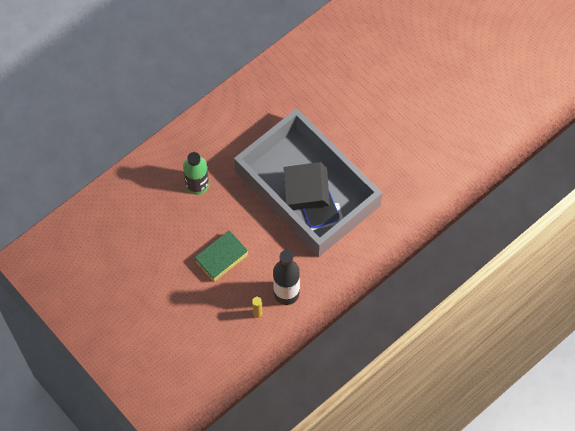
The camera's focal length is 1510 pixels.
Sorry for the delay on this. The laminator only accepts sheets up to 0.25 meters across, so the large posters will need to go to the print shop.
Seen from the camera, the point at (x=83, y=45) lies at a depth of 4.79 meters.
